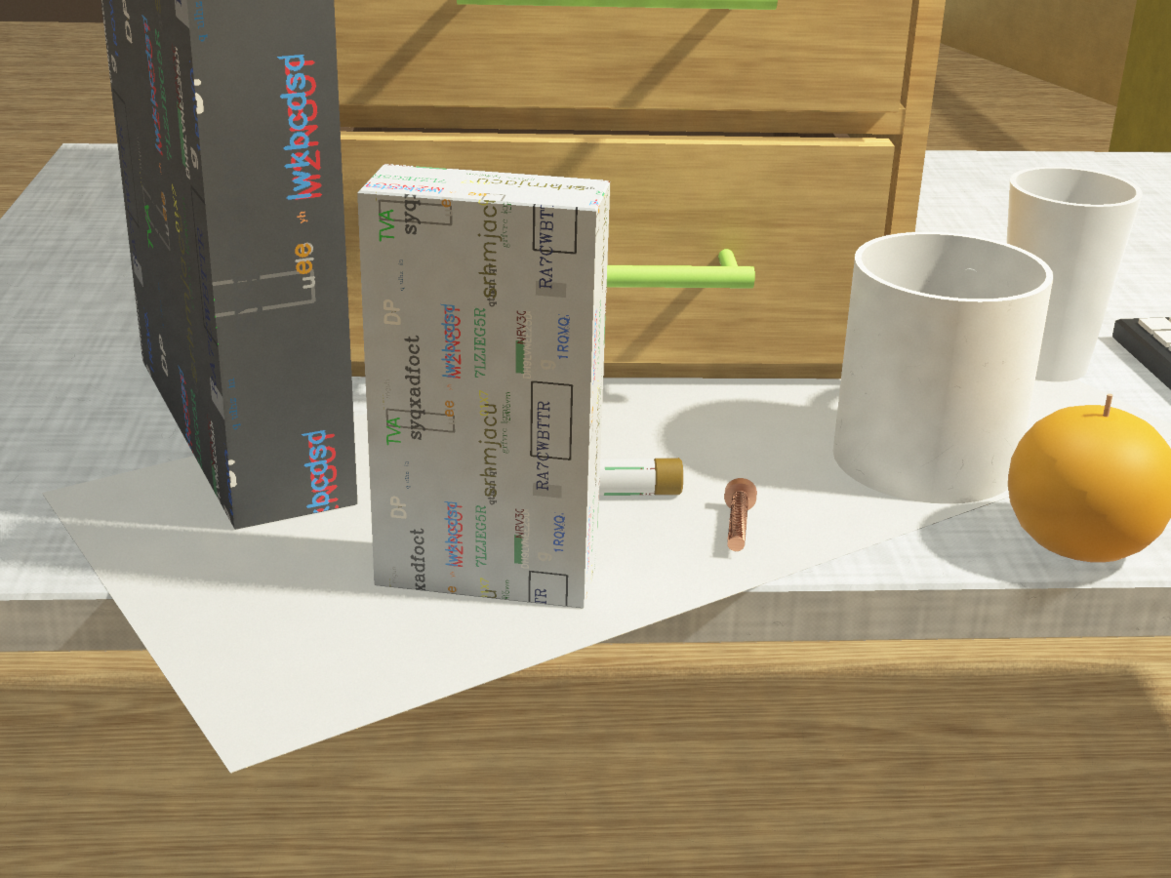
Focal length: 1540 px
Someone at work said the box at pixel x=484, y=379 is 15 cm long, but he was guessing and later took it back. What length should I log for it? Roughly 17.8 cm.
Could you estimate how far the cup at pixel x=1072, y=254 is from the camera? Roughly 81.7 cm.
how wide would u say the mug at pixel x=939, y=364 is Roughly 8.8 cm.
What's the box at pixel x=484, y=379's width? Roughly 9.4 cm.
